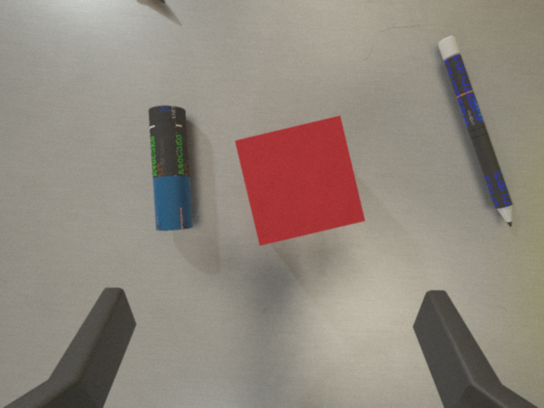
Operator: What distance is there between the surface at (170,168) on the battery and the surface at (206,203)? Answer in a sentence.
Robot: The Euclidean distance from the surface at (170,168) on the battery to the surface at (206,203) measures 33 mm.
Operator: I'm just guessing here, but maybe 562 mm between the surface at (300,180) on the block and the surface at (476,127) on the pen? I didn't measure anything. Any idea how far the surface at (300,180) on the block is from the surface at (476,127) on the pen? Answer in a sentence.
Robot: From the surface at (300,180) on the block to the surface at (476,127) on the pen it is 119 mm.
